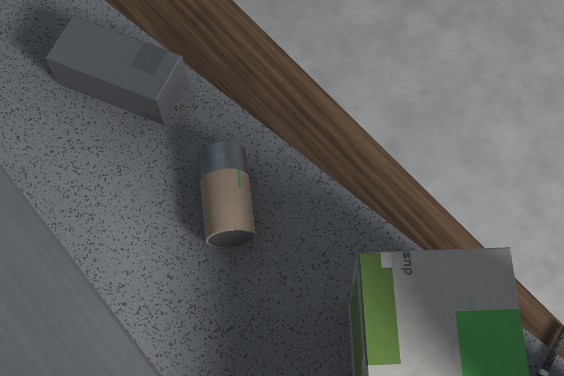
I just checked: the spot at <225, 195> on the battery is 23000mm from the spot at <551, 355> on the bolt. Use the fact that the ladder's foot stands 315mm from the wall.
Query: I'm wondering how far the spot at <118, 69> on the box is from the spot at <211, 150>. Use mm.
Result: About 70mm.
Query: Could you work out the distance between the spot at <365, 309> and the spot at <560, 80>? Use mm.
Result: About 978mm.
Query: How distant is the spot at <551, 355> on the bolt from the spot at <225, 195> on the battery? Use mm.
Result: Roughly 180mm. The 23000mm figure must have the wrong number or unit.
